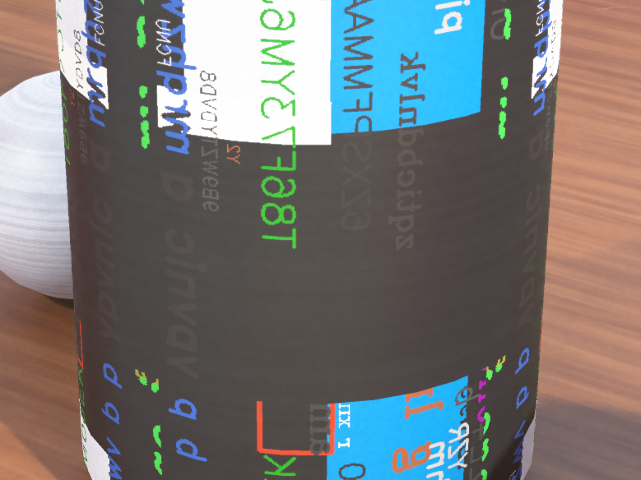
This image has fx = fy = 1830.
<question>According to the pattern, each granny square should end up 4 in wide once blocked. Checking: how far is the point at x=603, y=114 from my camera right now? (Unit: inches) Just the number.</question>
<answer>17.1</answer>
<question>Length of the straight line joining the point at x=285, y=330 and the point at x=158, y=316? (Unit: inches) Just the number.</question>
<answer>0.7</answer>
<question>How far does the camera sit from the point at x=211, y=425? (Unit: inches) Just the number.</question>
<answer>10</answer>
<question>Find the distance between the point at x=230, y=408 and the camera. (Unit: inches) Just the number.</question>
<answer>9.9</answer>
